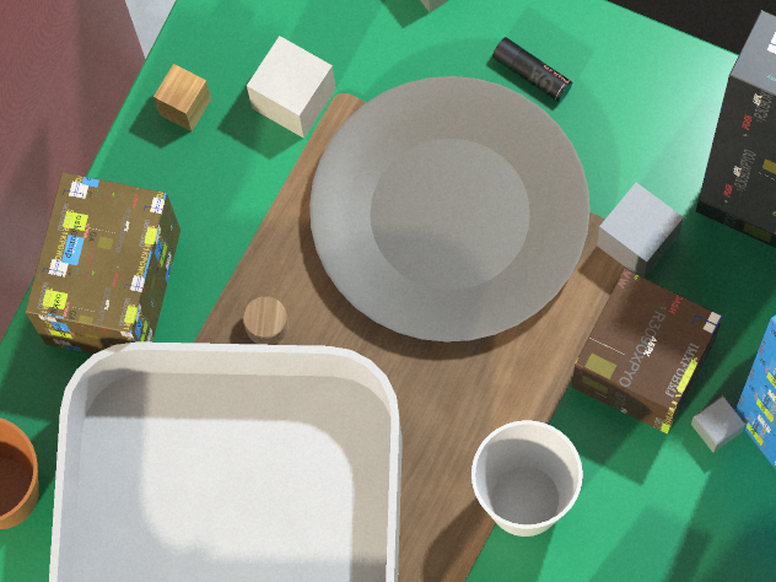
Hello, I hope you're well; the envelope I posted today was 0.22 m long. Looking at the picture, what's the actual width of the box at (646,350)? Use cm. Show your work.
Distance from the camera ≈ 196.1 cm
Endpoints: (595, 325), (697, 376)
Apparent size = sqrt((697 - 595)^2 + (376 - 325)^2) = 114 px
Focal length ≈ 2450 px
True size = distance from the camera * apparent size / focal length = 196.1 * 114 / 2450 = 9.1 cm
